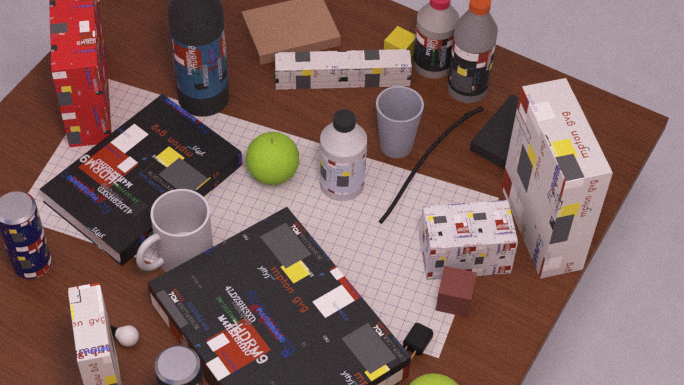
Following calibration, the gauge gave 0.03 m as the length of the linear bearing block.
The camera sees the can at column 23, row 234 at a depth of 1.65 m.
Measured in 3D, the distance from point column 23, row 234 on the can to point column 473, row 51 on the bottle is 0.67 m.
